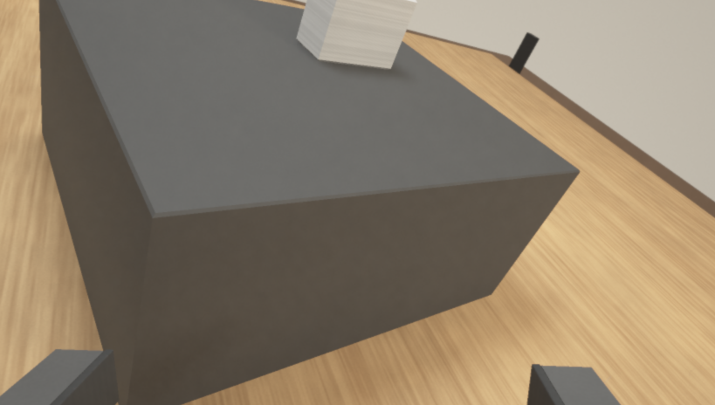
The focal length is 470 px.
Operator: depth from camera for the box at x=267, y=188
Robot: approximately 13.7 centimetres
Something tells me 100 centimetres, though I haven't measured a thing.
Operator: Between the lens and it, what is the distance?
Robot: approximately 13.7 centimetres
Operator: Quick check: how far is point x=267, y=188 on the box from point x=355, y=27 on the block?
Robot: approximately 13.1 centimetres
